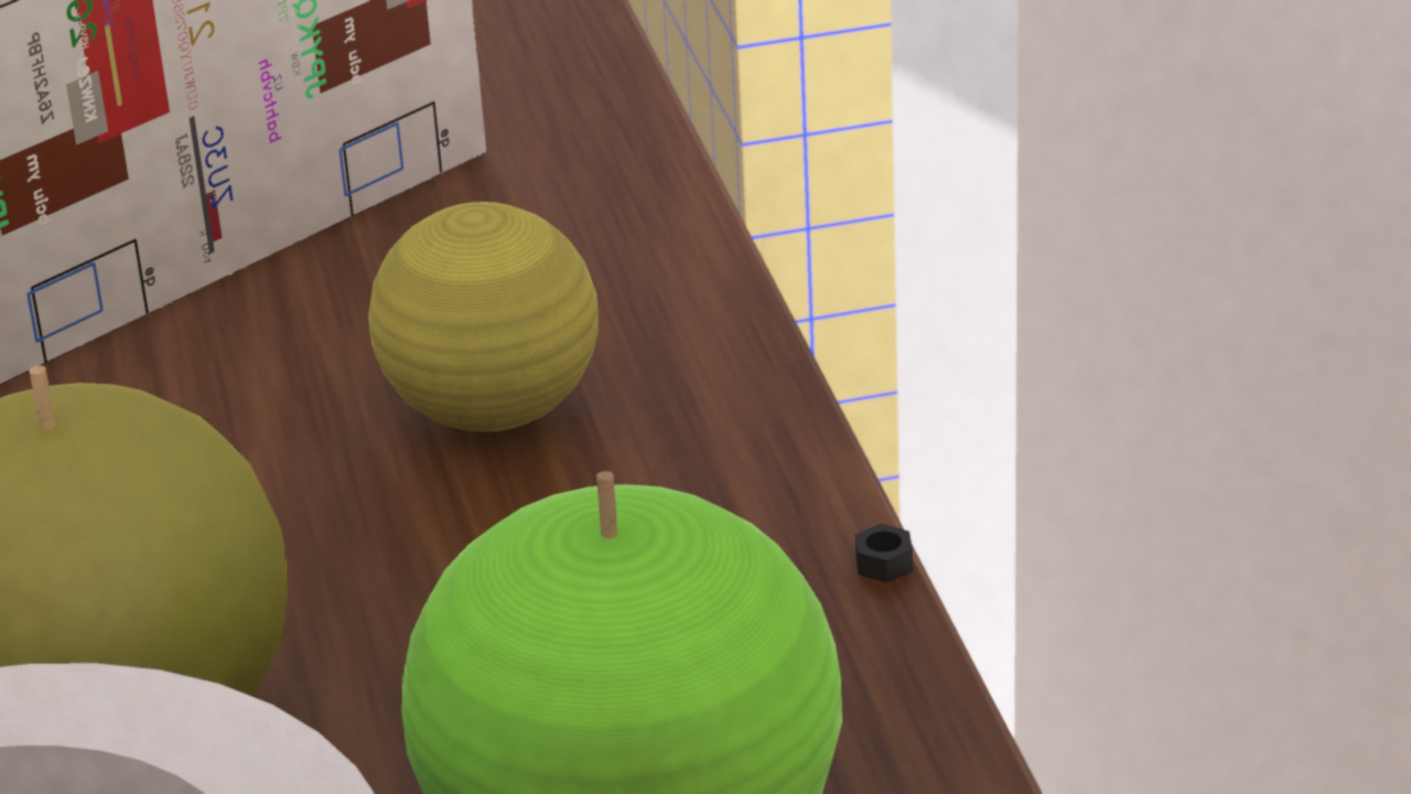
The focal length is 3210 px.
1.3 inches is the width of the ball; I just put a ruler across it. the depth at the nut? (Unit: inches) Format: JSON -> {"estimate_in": 17.3}
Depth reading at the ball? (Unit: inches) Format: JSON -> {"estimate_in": 17.9}
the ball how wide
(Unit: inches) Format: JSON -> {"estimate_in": 1.3}
